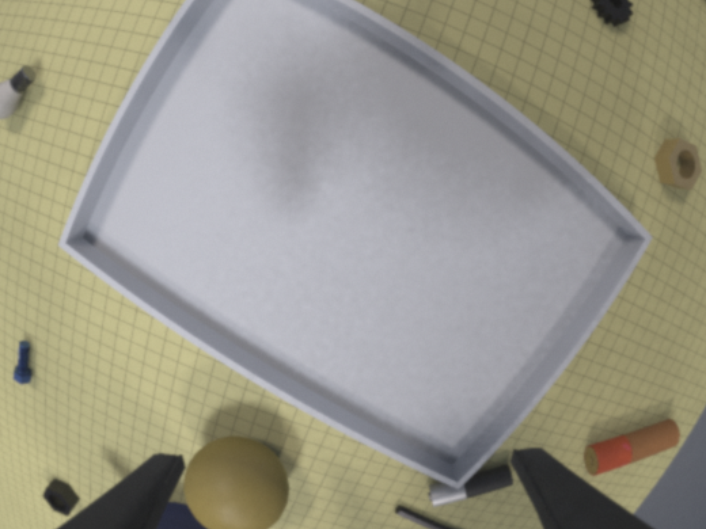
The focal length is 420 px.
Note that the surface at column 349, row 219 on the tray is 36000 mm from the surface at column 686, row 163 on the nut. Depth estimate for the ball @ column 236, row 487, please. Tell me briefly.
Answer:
That's 170 mm.
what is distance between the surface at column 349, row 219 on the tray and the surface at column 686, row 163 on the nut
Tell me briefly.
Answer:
About 197 mm, going by the photo. Is 36000 mm a typo?
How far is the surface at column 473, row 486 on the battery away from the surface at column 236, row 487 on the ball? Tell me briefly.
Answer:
About 134 mm, straight-line.
